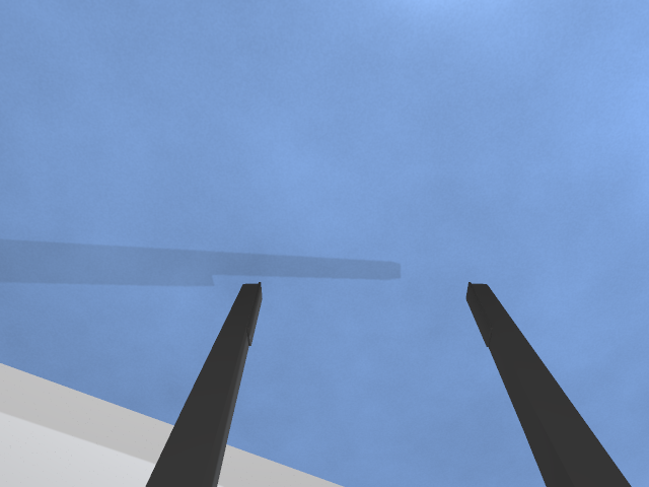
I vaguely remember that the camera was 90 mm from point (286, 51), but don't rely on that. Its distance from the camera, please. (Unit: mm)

128 mm

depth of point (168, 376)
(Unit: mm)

180 mm

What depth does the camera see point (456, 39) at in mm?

128 mm

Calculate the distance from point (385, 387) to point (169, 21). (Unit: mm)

149 mm

